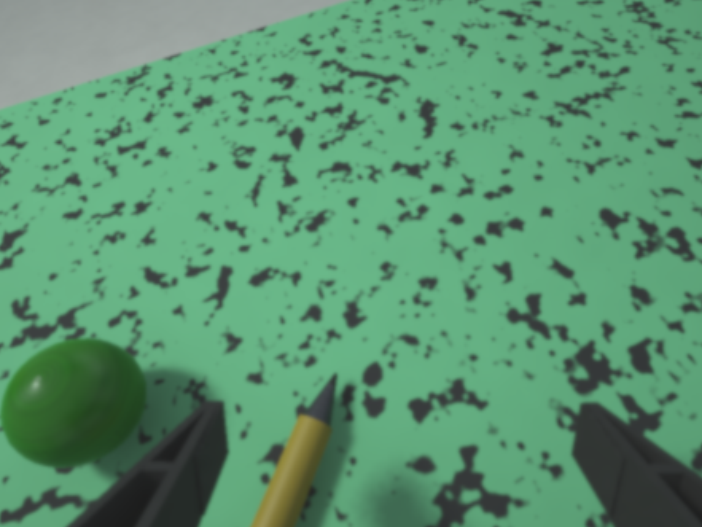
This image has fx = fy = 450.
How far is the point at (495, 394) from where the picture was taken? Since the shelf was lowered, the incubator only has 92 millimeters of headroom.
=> Its depth is about 156 millimeters.
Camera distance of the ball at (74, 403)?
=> About 134 millimeters from the camera.
